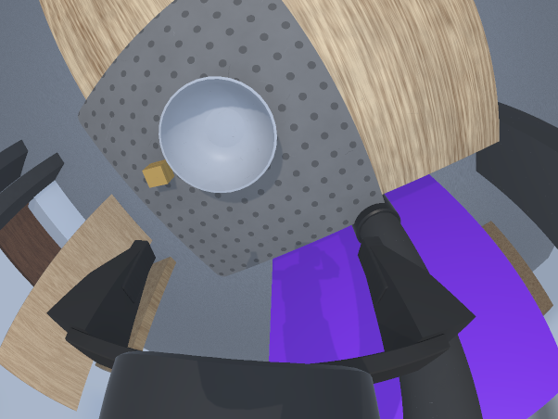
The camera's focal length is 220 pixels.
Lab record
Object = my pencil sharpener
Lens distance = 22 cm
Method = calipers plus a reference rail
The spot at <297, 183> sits 34.3 cm from the camera.
